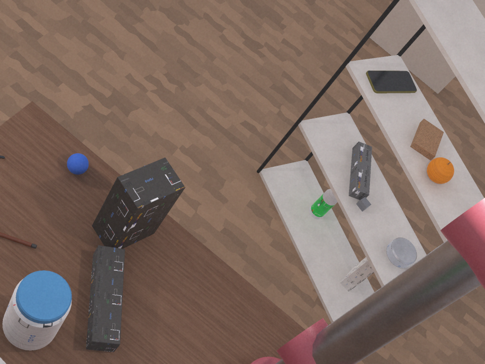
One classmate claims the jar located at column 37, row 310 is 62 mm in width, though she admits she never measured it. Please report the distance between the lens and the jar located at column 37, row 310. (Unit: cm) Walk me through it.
Actual size ≈ 8.5 cm
Opposite edges: (11, 297), (62, 323)
Size in the image = √((62 − 11)² + (323 − 297)²) = 57 px
Focal length ≈ 760 px
Depth = focal length × actual size / size in the image = 760 × 8.5 / 57 = 113.3 cm
